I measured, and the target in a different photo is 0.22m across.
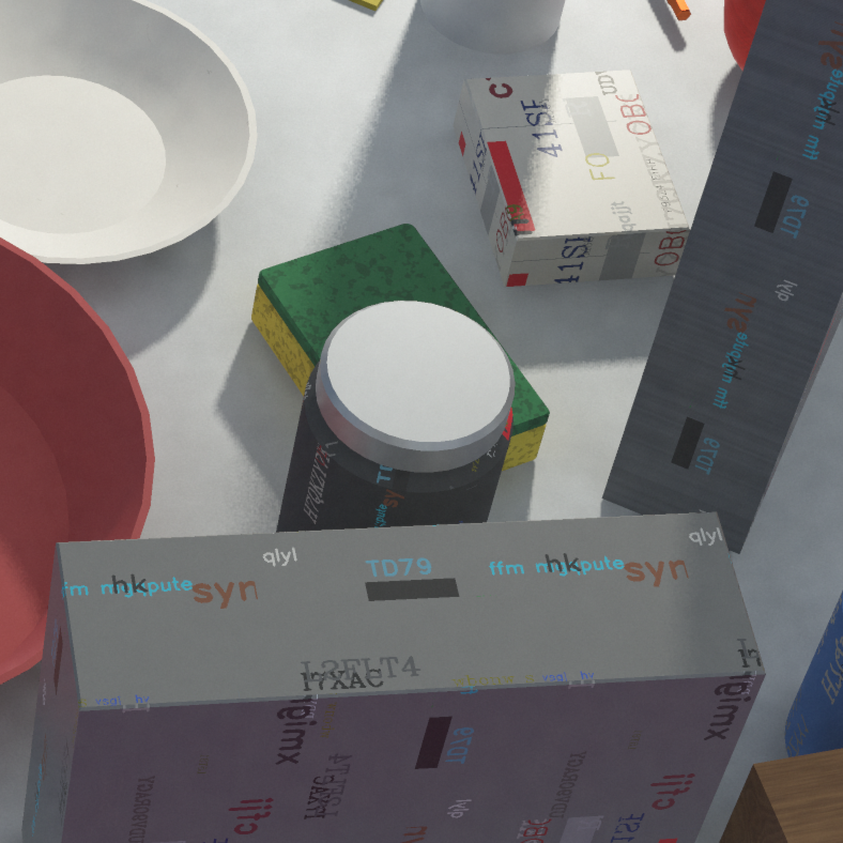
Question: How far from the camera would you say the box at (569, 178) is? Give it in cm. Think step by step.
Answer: True size ≈ 7.7 cm
Opposite edges: (472, 184), (668, 170)
Apparent size = √((668 - 472)² + (184 - 170)²) = 196 px
Focal length ≈ 3210 px
Distance = focal length × true size / apparent size = 3210 × 7.7 / 196 = 126.1 cm
